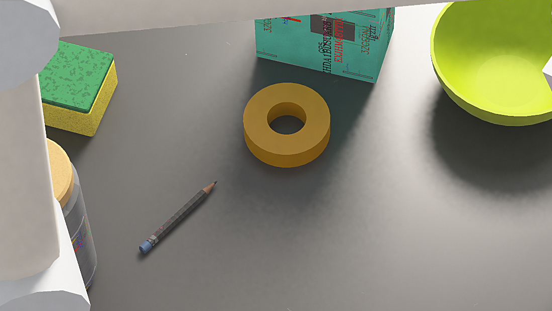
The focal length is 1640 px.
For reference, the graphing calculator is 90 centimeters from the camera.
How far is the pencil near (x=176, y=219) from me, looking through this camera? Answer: 129 centimeters from the camera.
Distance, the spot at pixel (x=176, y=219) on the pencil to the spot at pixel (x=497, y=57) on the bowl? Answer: Around 31 centimeters.
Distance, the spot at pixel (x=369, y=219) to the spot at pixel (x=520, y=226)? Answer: Looks like 12 centimeters.
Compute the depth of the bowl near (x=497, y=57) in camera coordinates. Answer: About 137 centimeters from the camera.
